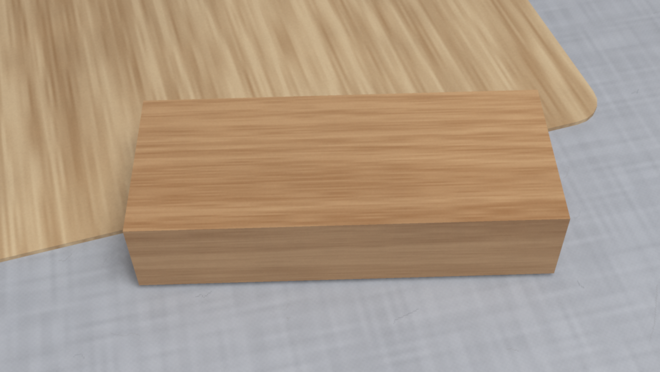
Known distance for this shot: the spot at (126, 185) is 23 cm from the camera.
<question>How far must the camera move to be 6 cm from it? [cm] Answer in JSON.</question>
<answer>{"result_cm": 17}</answer>
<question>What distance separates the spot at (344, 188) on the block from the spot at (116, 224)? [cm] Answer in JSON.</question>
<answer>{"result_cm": 6}</answer>
